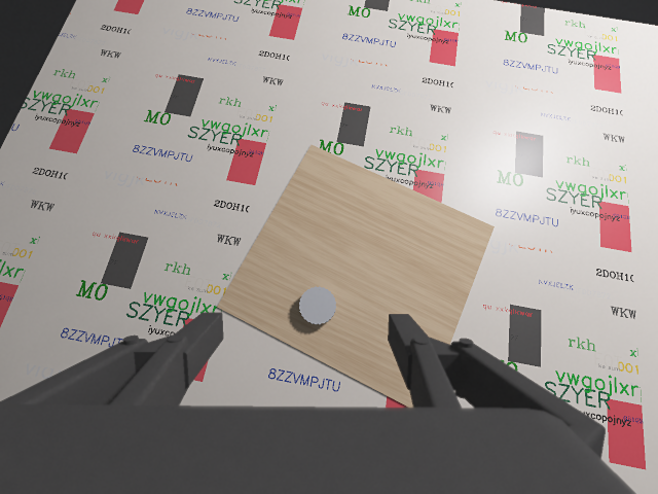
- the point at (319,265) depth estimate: 17.4 inches.
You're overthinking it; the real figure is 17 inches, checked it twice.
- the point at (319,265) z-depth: 17 inches.
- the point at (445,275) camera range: 17 inches.
